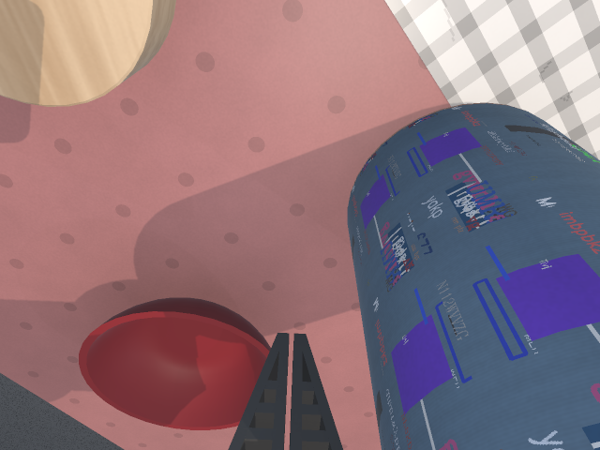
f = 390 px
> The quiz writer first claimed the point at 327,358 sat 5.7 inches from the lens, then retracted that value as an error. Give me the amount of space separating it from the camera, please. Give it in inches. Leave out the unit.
7.5
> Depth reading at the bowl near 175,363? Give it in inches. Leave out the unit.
7.3
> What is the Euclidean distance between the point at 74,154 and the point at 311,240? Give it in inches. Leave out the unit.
3.4
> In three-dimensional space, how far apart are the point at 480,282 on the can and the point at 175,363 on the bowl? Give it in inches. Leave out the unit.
6.4
